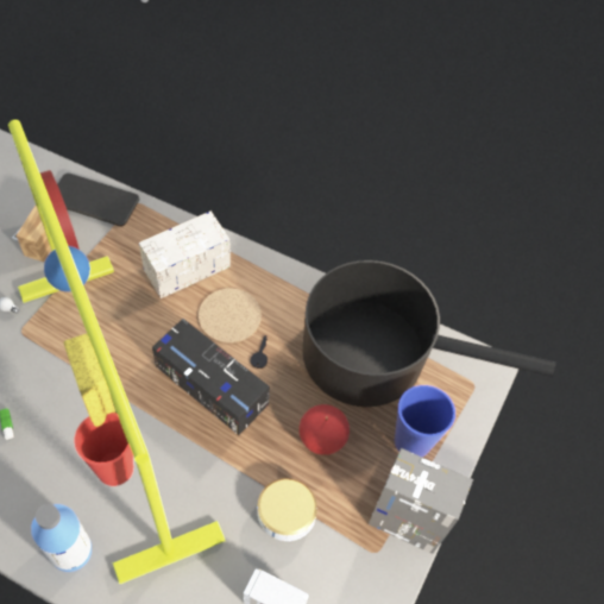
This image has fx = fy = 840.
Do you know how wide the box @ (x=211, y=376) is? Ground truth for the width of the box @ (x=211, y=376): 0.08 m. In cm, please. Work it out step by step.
Physical size = 8.0 cm (your figure)
No estimate is needed, so the answer is 8.0 cm.
